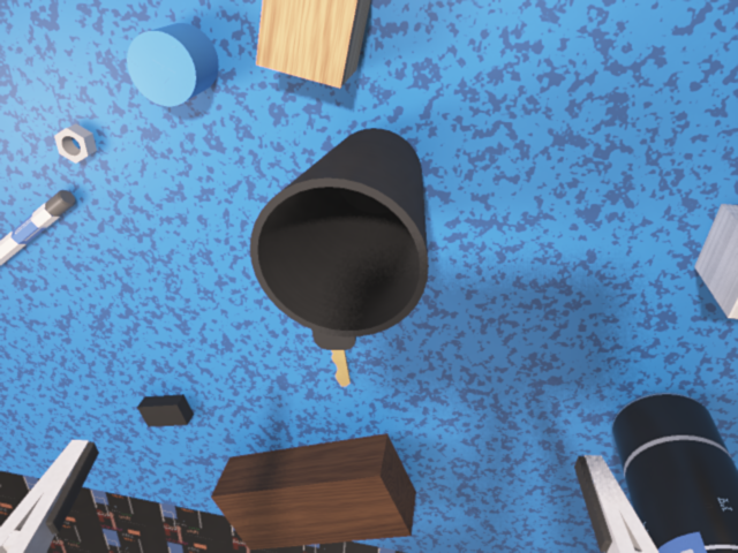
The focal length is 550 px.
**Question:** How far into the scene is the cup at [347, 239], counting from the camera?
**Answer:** Approx. 261 mm

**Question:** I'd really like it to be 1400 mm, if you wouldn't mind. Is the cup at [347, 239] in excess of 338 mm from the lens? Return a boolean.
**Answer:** False

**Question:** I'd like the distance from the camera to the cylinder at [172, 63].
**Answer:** Approx. 237 mm

